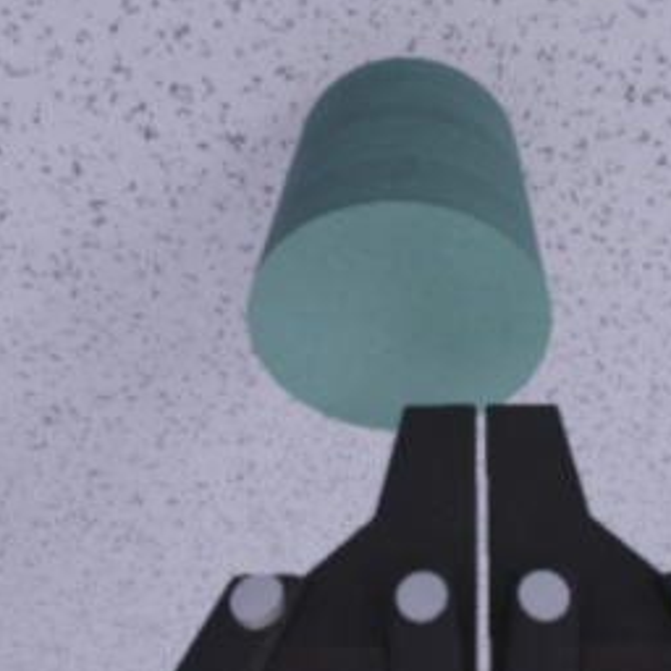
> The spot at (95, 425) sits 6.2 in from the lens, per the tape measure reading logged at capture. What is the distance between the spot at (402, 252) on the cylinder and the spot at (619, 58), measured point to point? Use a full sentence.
Going straight from the spot at (402, 252) on the cylinder to the spot at (619, 58) covers 2 in.
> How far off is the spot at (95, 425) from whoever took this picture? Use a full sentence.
The spot at (95, 425) has a depth from the camera of 6.2 in.
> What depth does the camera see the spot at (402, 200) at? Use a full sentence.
Along the camera's viewing axis, the spot at (402, 200) is 2.6 in out.
